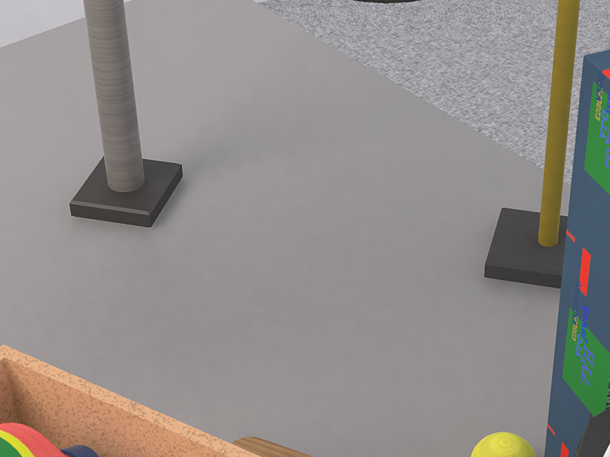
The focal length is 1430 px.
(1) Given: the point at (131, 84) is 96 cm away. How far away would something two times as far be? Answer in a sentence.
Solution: Going by the figure you gave, it's 192 cm.
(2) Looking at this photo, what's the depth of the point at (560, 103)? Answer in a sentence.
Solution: It's 87 cm away.
